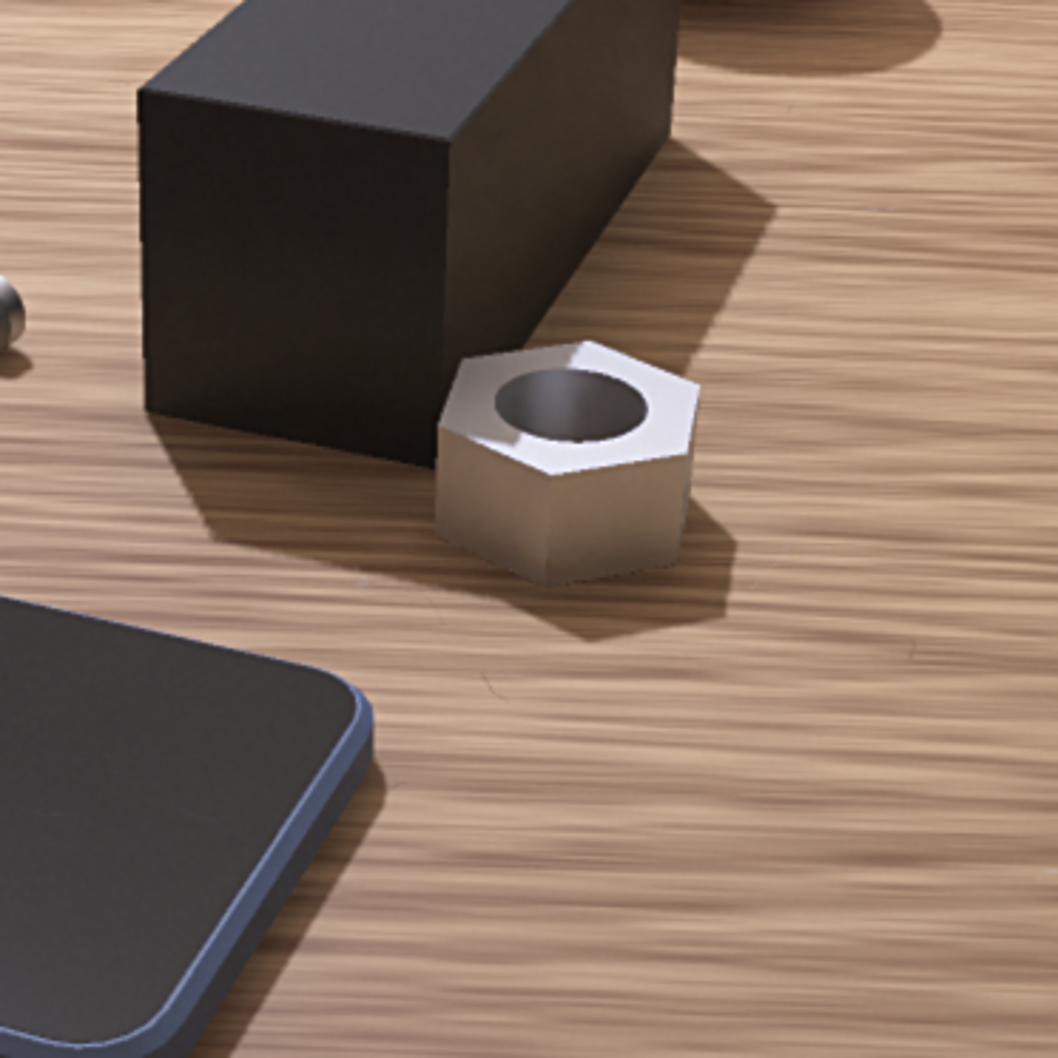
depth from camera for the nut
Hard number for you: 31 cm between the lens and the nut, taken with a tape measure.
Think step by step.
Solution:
Depth ≈ 31.0 cm (from the question)
Answer: 31.0 cm
